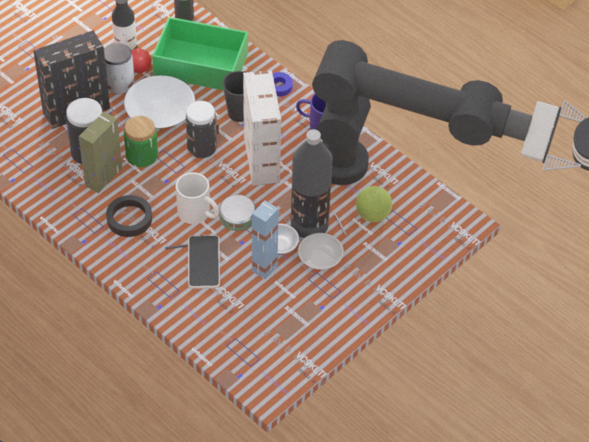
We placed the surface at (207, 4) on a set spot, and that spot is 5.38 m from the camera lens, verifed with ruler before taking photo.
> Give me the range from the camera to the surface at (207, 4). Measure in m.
5.38 m.
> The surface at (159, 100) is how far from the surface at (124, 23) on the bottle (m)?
0.21 m.
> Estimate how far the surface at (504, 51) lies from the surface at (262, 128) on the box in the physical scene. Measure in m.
1.88 m.
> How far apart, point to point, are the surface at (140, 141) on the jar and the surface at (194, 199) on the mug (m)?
0.21 m.
